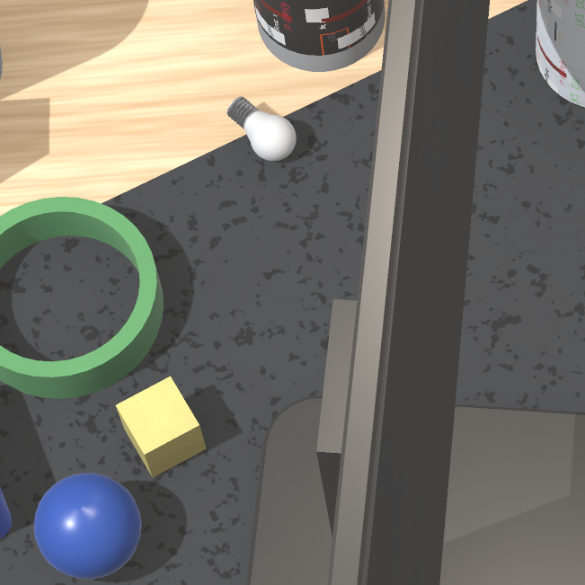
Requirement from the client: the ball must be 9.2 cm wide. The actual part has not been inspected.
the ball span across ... 4.6 cm
